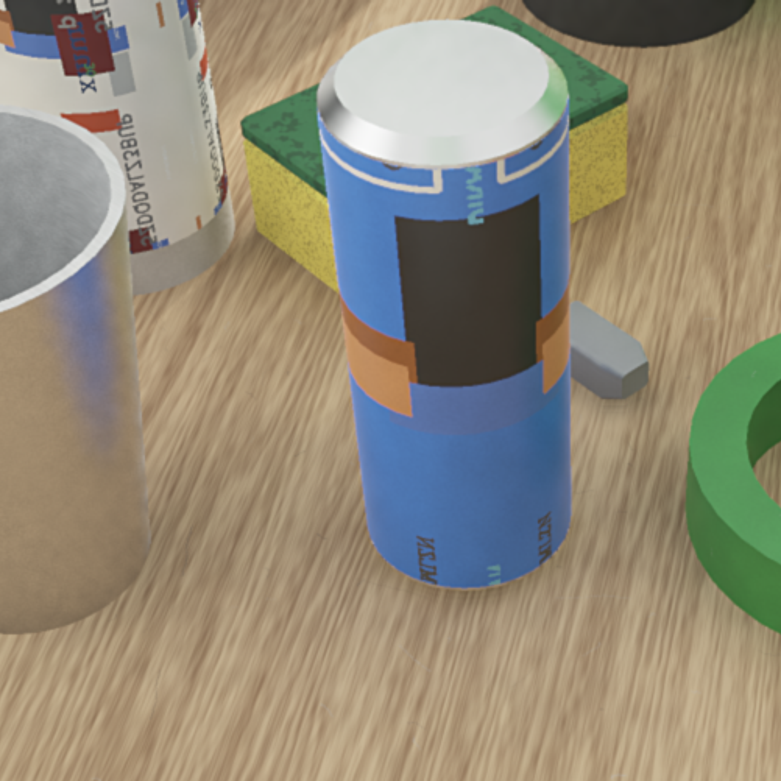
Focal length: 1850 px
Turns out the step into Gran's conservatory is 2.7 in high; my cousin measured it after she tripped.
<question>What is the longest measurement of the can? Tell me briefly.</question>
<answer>I'd put the can at 5.4 in.</answer>
